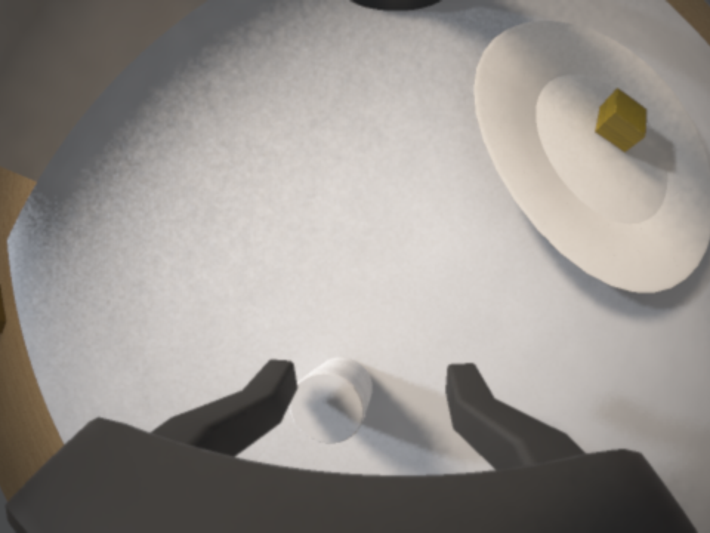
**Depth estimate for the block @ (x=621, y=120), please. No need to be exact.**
Around 12cm

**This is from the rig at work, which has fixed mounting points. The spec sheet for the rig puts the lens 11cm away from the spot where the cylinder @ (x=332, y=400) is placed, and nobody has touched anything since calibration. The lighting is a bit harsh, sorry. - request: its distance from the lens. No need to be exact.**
11cm

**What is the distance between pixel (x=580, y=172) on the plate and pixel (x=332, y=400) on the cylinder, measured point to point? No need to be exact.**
Around 17cm

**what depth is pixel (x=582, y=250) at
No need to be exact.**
Around 12cm

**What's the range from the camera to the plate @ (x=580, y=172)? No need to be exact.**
Around 14cm

